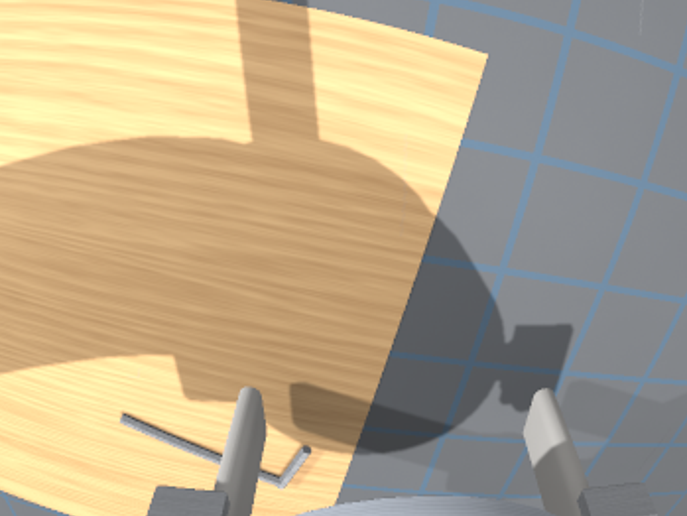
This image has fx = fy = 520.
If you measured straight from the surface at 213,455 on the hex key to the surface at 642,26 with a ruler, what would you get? roughly 17 cm
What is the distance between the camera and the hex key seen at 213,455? roughly 16 cm
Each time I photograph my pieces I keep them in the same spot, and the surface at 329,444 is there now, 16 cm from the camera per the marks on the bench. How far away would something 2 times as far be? 32 cm
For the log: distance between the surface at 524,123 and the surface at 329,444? roughly 11 cm
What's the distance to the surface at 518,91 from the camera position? roughly 11 cm
